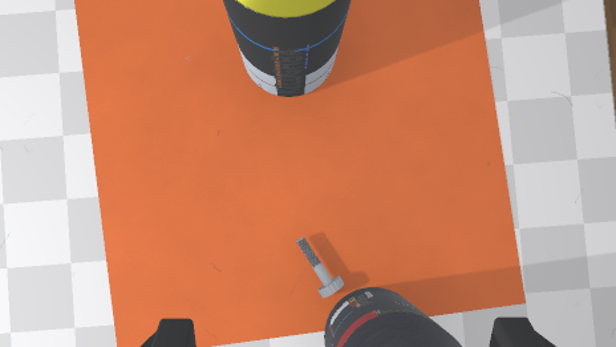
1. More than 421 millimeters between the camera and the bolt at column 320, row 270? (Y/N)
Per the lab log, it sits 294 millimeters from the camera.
N
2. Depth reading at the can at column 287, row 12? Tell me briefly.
179 millimeters.
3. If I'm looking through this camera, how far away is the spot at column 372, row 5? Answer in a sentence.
The camera is 316 millimeters from the spot at column 372, row 5.
